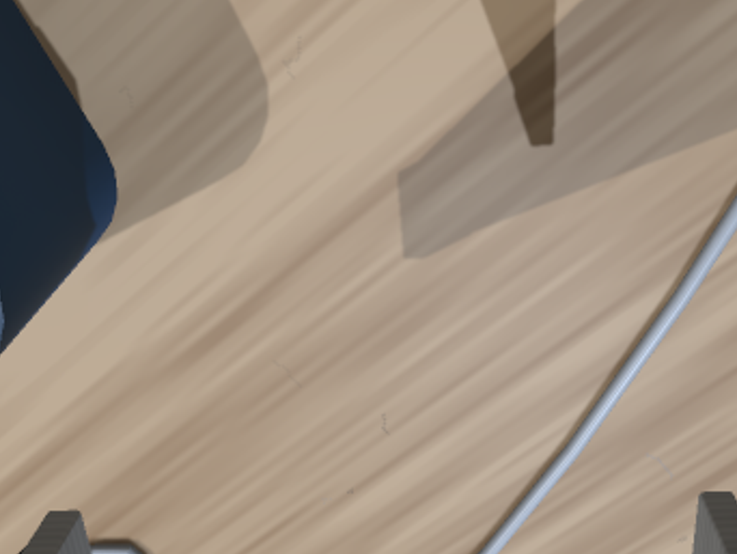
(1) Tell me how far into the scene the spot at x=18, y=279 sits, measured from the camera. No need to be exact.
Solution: 14 cm
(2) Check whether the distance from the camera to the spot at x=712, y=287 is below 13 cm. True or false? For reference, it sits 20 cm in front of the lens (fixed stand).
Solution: False
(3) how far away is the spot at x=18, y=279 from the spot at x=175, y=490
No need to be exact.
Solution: 10 cm
